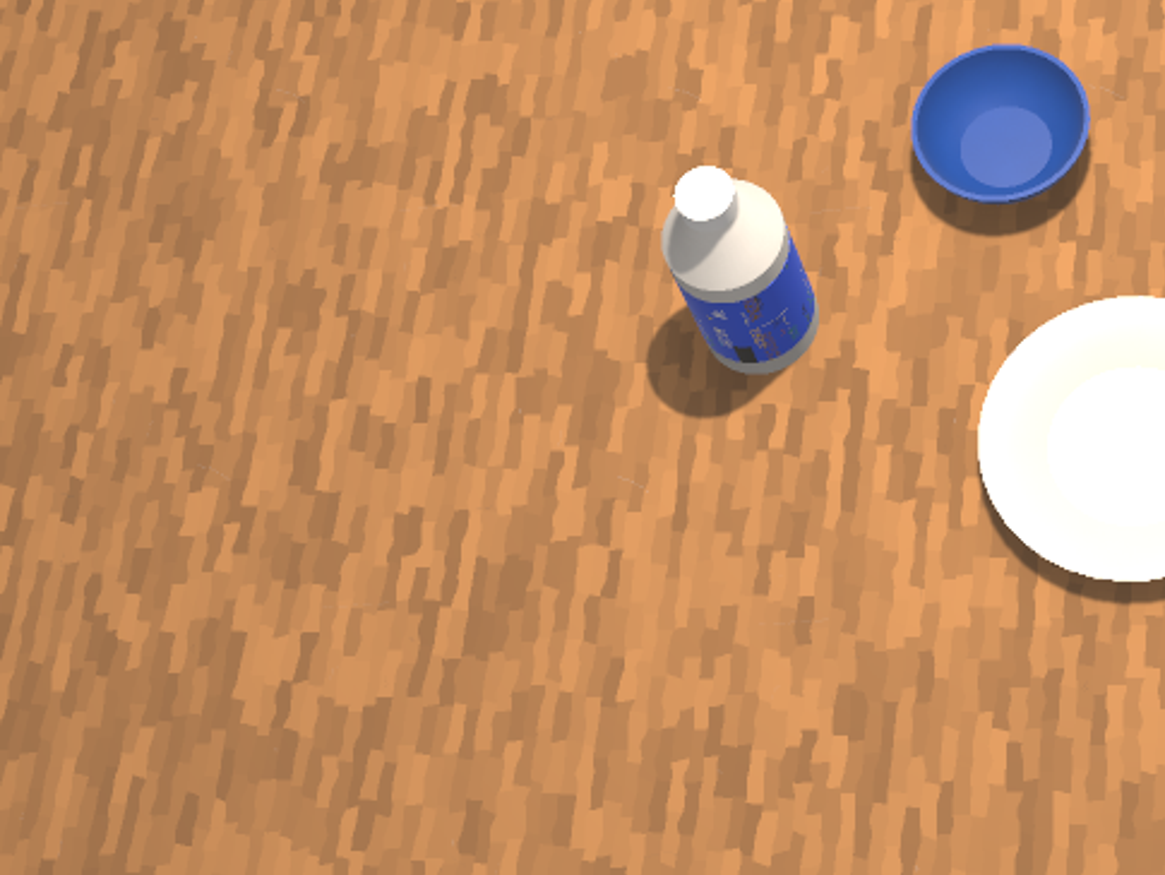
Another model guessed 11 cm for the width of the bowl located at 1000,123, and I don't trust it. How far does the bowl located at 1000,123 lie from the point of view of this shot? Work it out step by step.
True span ≈ 9.2 cm
Edge pixels: (940, 183), (1061, 63)
Apparent span = √((1061 − 940)² + (183 − 63)²) = 170 px
Focal length ≈ 2760 px
Depth = focal length × true span / apparent span = 2760 × 9.2 / 170 = 149.4 cm
